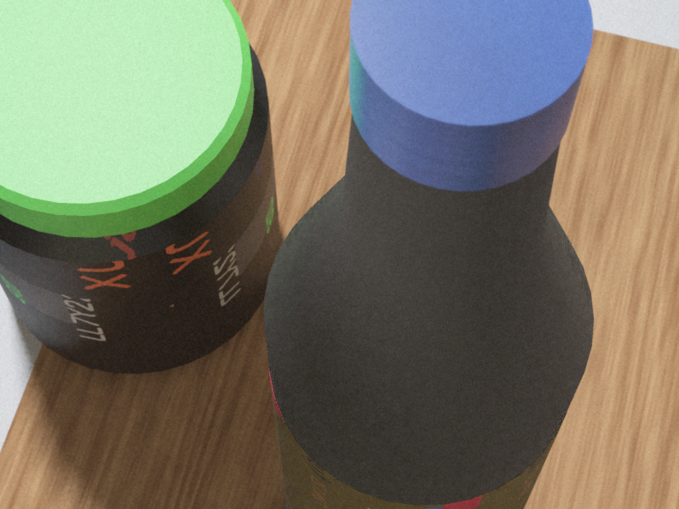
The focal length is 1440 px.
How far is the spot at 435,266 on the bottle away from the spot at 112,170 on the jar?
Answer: 5.1 in
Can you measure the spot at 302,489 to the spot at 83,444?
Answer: 4.3 in
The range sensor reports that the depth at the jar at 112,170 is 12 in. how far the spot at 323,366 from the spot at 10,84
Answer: 4.7 in
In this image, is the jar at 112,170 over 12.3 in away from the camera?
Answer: No
